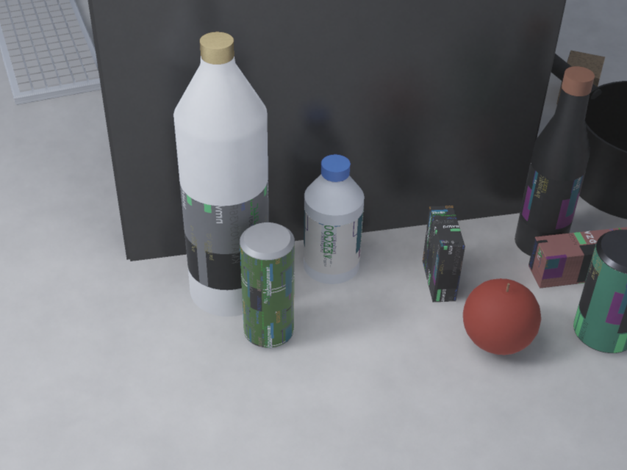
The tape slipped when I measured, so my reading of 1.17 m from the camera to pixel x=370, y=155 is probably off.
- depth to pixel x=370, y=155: 1.07 m.
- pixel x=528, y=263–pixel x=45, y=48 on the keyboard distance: 0.77 m.
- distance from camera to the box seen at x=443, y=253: 1.01 m.
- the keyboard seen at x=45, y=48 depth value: 1.41 m.
